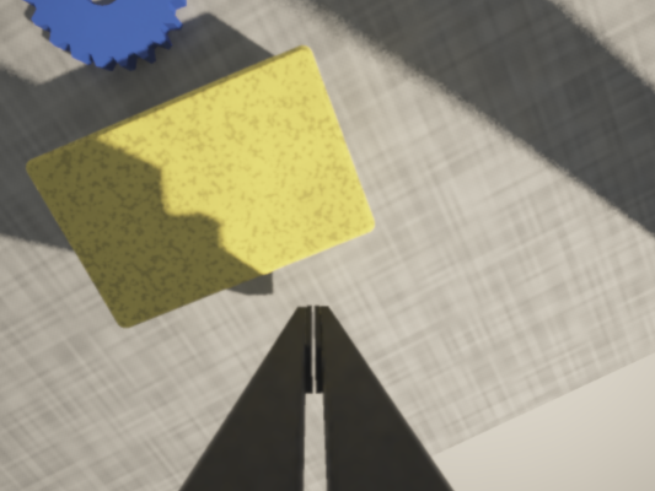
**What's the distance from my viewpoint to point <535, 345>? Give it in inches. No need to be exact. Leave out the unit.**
7

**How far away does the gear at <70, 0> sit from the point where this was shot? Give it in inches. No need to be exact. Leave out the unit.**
4

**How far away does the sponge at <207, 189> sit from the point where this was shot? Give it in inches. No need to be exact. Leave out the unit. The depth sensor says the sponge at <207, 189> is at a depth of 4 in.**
4

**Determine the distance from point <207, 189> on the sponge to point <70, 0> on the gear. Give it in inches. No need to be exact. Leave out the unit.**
4

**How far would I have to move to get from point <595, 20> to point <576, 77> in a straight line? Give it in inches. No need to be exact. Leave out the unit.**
1

